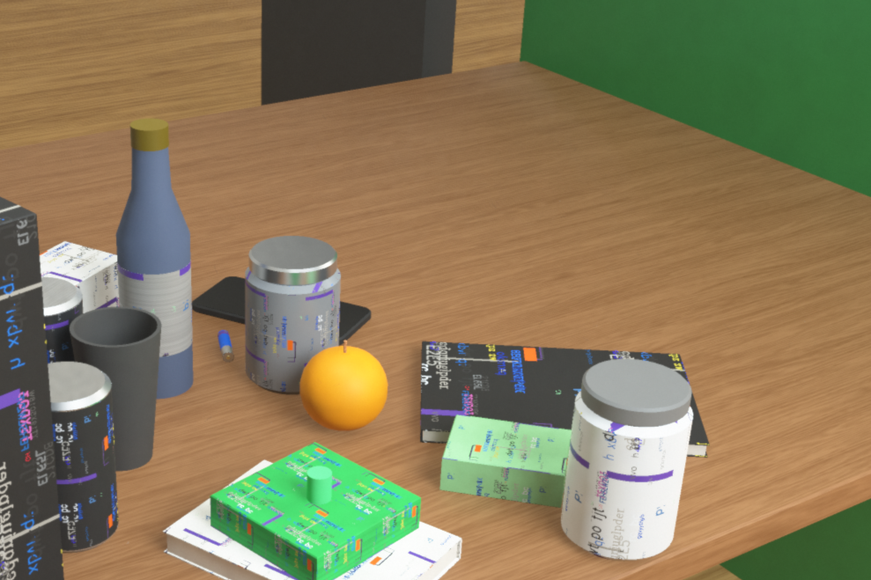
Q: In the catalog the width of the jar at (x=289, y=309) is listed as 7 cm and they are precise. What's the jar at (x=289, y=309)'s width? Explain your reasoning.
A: Actual span ≈ 7.0 cm (as stated)
There's nothing to calculate: the width is 7.0 cm.
